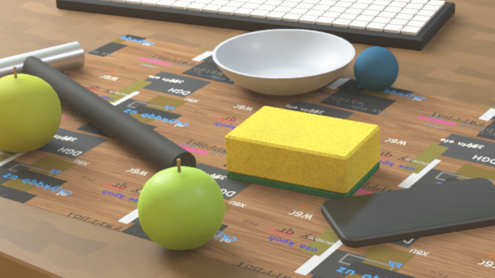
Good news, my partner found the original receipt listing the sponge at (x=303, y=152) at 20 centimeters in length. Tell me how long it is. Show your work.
Real size = 20.0 cm (from the question)
No estimate is needed, so the answer is 20.0 cm.
